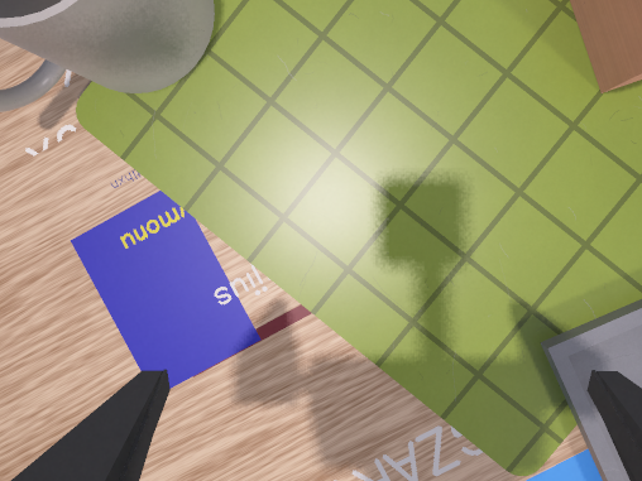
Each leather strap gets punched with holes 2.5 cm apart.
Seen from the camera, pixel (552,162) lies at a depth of 29 cm.
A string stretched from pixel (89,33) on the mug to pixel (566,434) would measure 29 cm.
